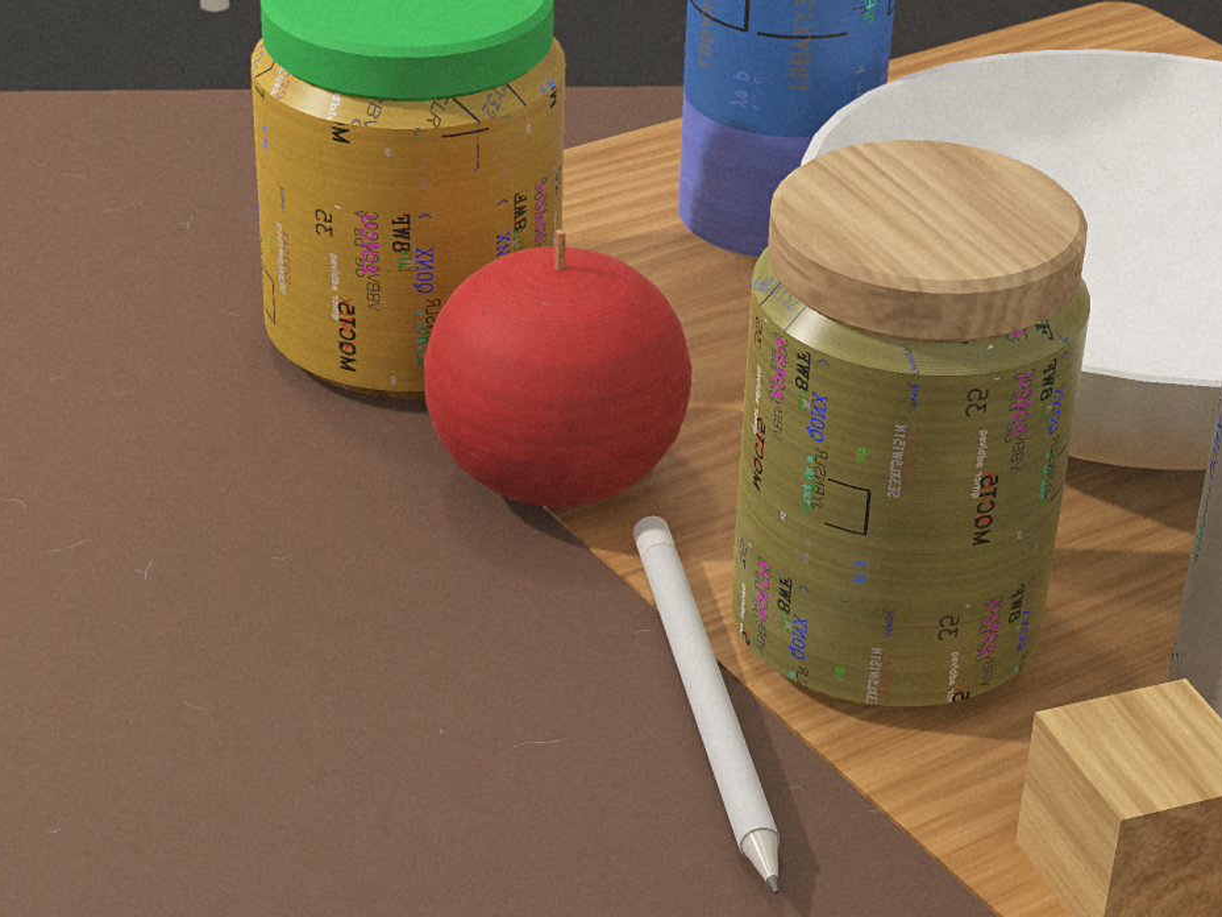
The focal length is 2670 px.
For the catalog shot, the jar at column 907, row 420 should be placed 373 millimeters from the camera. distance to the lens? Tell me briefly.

566 millimeters.

